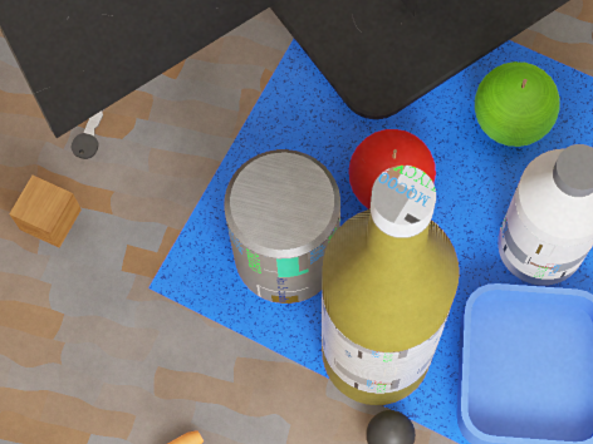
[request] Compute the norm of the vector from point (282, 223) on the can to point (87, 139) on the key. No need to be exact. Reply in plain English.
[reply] About 21 cm, straight-line.
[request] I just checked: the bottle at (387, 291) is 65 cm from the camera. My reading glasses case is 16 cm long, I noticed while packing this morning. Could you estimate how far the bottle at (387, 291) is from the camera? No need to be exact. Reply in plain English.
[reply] The stated value is 65 cm.
